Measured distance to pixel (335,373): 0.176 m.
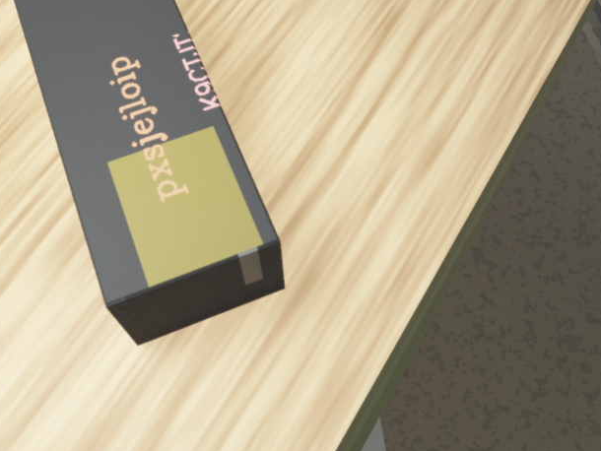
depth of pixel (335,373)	0.176 m
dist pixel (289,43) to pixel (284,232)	0.068 m
